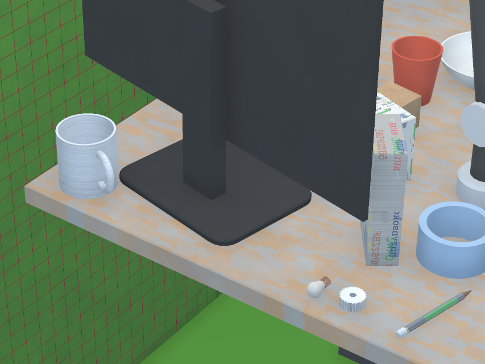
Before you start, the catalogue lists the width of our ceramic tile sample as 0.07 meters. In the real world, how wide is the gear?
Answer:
0.03 meters
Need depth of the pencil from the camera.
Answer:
1.68 meters
